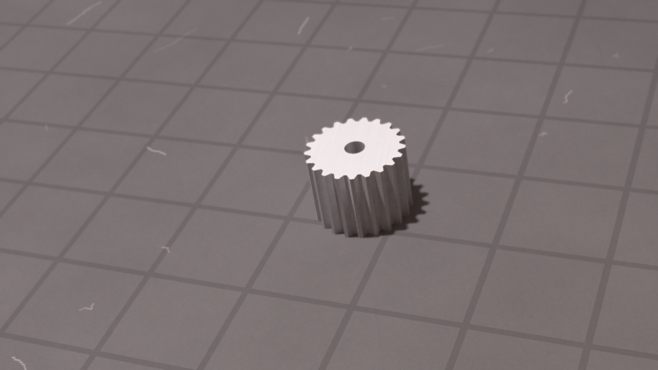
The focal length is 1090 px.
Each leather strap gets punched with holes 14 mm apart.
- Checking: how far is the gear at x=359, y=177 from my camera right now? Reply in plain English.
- It's 298 mm away.
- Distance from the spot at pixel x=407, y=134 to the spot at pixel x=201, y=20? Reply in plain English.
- Around 118 mm, point to point.
